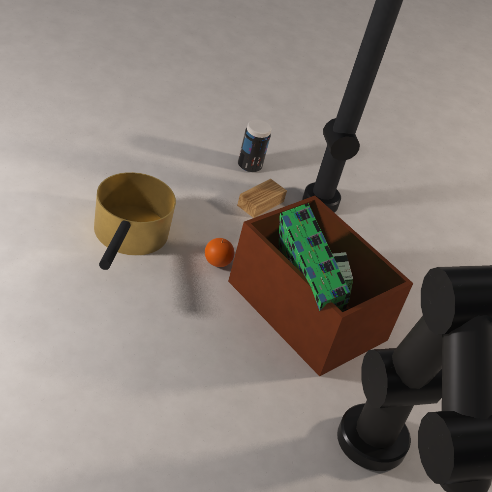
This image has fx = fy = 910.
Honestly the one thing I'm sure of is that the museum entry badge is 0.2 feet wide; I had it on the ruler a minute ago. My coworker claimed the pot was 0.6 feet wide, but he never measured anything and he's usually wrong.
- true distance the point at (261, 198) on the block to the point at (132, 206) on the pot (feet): 1
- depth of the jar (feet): 7.2
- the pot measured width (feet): 0.5
